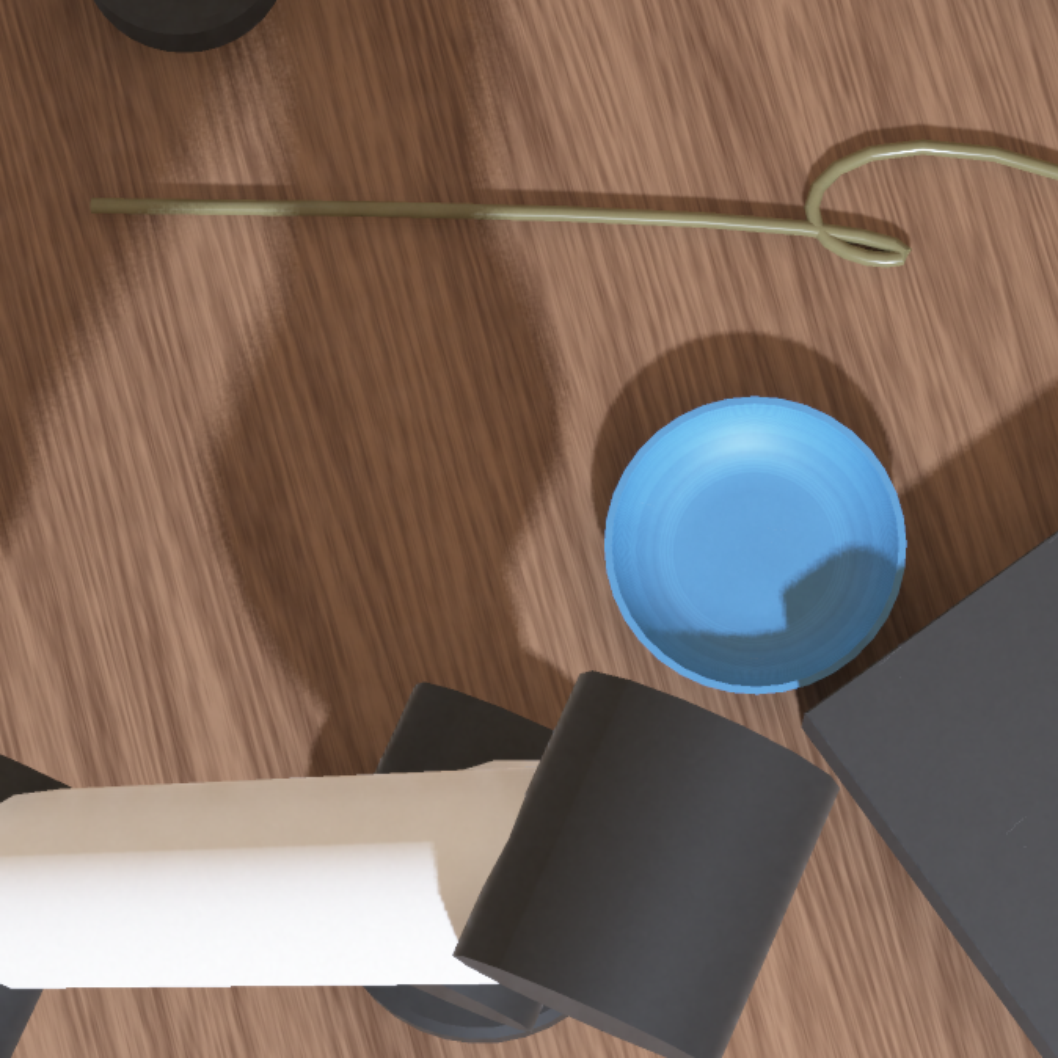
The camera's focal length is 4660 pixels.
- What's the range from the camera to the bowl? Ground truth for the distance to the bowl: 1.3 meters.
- 1.3 meters.
